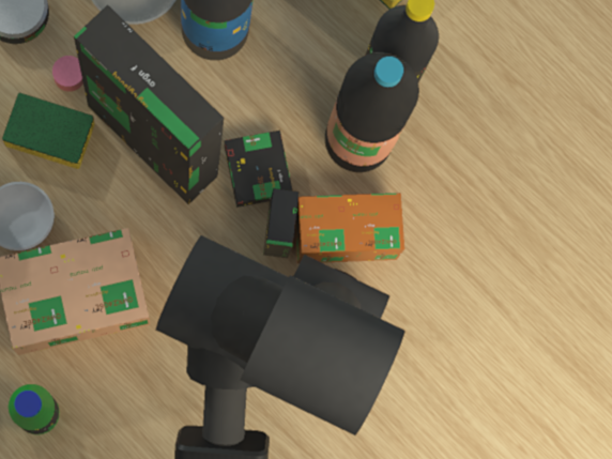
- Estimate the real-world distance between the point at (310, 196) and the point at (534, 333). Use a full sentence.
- The distance from the point at (310, 196) to the point at (534, 333) is 0.33 m.
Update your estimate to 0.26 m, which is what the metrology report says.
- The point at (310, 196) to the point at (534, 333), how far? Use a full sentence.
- The direct distance between the point at (310, 196) and the point at (534, 333) works out to 0.26 m.
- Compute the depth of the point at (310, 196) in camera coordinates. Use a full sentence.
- In camera coordinates, the point at (310, 196) has a depth of 1.54 m.
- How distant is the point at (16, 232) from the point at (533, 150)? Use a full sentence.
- A straight line from the point at (533, 150) to the point at (16, 232) would be 0.52 m long.
